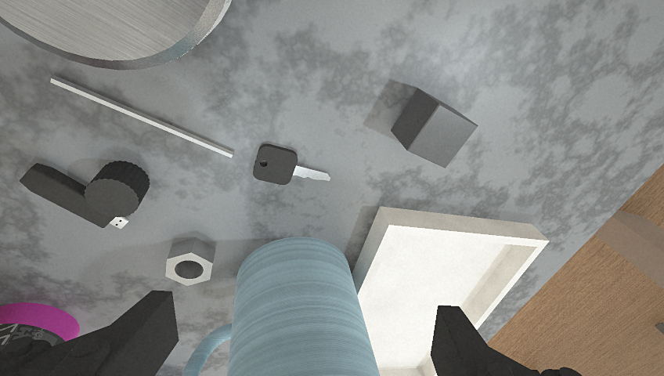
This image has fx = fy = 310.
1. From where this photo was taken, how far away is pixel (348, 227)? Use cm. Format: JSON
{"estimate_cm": 21.2}
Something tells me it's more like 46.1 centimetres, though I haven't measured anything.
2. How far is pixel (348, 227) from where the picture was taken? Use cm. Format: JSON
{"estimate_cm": 21.2}
